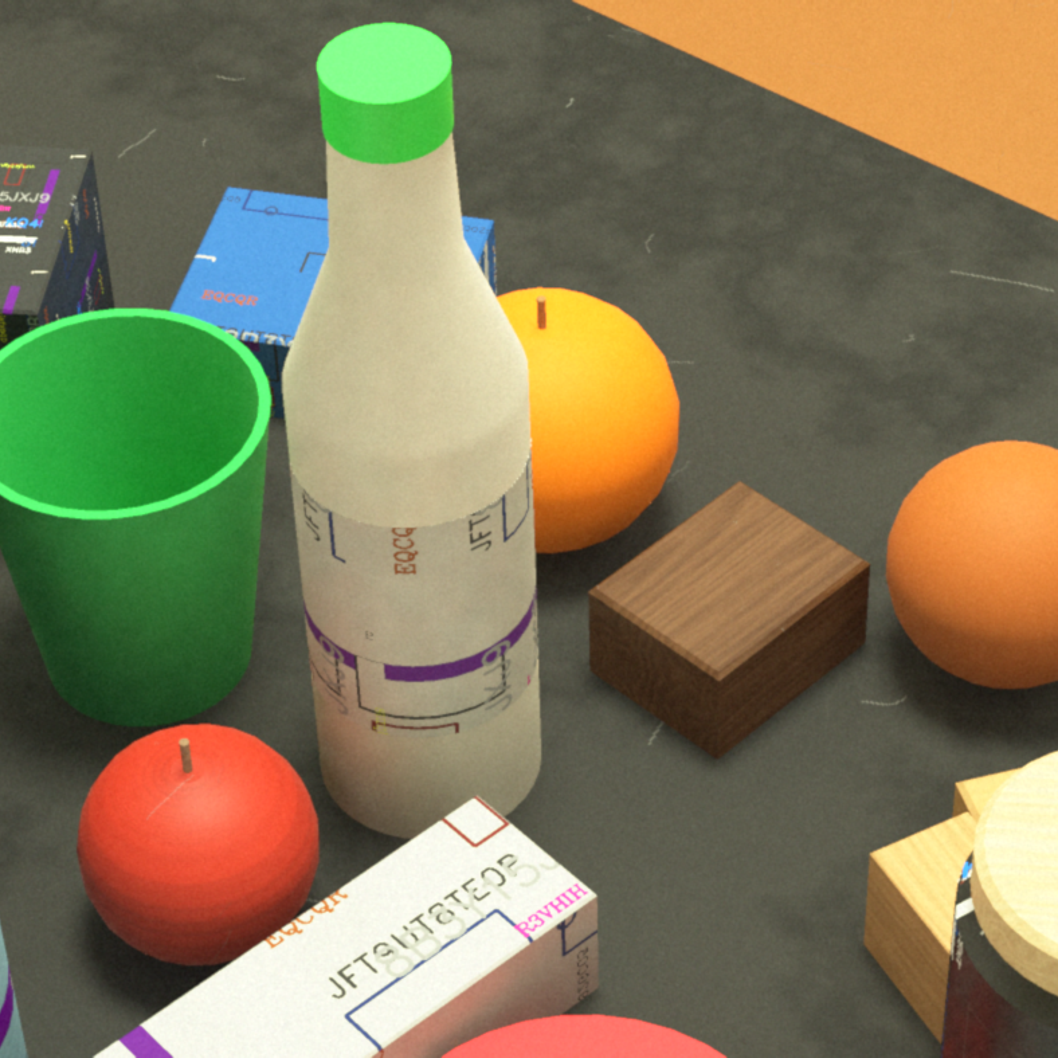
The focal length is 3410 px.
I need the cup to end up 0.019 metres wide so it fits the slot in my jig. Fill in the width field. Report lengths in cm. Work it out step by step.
Depth ≈ 89.3 cm
Endpoints: (7, 564), (265, 463)
Size in the image = √((265 − 7)² + (564 − 463)²) = 277 px
Real size = depth × size in the image / focal length = 89.3 × 277 / 3410 = 7.3 cm
